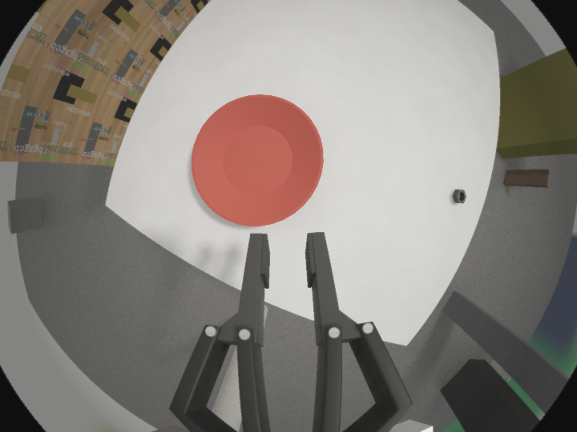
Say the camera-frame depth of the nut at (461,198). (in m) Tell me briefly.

The depth at the nut at (461,198) is 0.213 m.

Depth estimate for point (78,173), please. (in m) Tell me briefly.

The depth of point (78,173) is 0.953 m.

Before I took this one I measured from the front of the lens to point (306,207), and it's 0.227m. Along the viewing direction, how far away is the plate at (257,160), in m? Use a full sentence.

The distance from the camera to the plate at (257,160) is 0.218 m.

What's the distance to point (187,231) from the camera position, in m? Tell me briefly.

The distance from the camera to point (187,231) is 0.237 m.

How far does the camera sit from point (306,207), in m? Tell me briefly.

The range from the camera to point (306,207) is 0.227 m.

